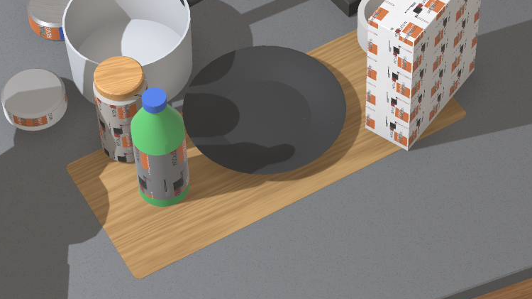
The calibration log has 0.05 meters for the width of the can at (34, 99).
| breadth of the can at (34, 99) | 0.05 meters |
